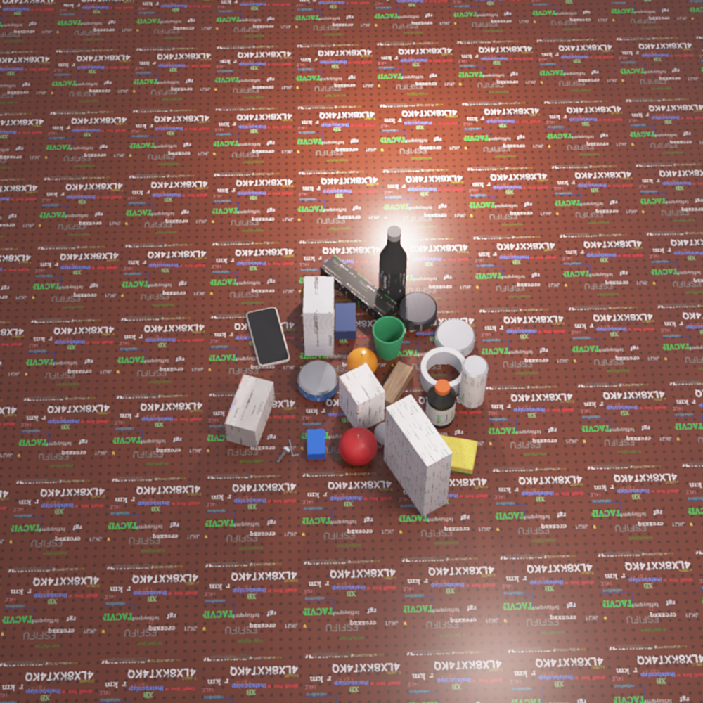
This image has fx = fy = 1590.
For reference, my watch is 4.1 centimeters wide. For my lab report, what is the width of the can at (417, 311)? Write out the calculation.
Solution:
Distance ≈ 341.5 cm
Opposite edges: (398, 311), (436, 311)
Size in the image = 436 - 398 = 38 px
Real size = distance * size in the image / focal length = 341.5 * 38 / 1590 = 8.2 cm
